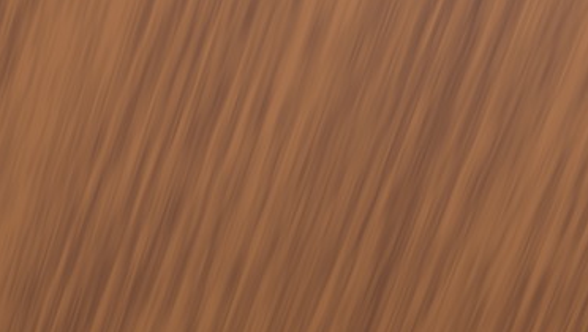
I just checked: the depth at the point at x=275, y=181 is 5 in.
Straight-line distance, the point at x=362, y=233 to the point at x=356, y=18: 1 in.
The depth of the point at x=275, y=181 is 5 in.
